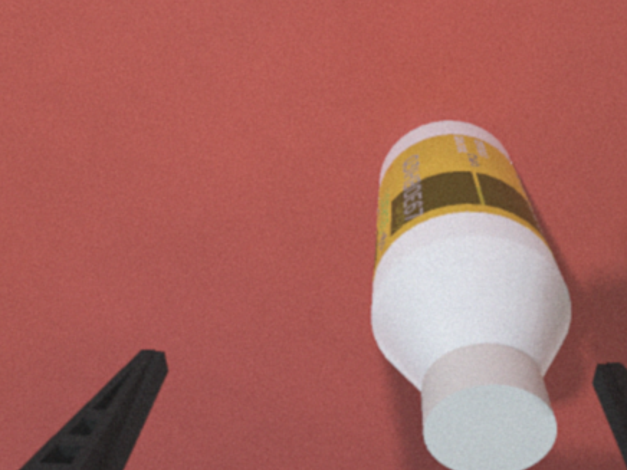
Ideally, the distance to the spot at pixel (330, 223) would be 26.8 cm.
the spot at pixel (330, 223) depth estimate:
25.9 cm
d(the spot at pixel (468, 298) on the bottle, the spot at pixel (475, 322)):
0.7 cm
